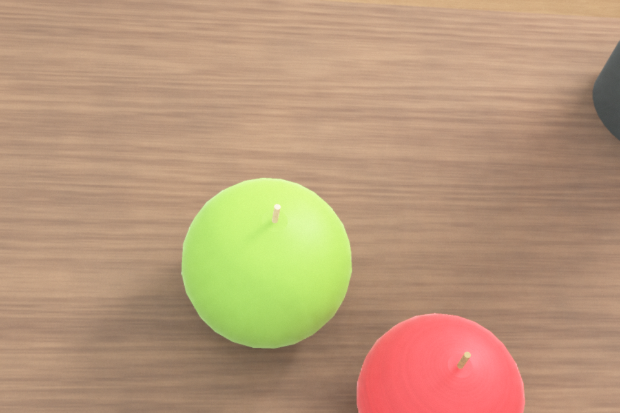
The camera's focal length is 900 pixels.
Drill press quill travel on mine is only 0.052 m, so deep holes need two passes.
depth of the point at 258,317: 0.36 m
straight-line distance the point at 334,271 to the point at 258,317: 0.04 m
